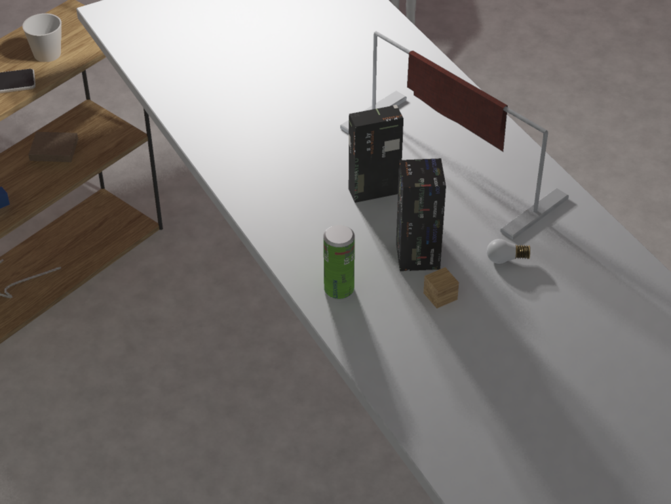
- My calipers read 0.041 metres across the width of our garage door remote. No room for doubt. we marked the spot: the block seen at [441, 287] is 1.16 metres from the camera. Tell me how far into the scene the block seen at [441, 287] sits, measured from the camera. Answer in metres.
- It's 1.16 metres, as stated.
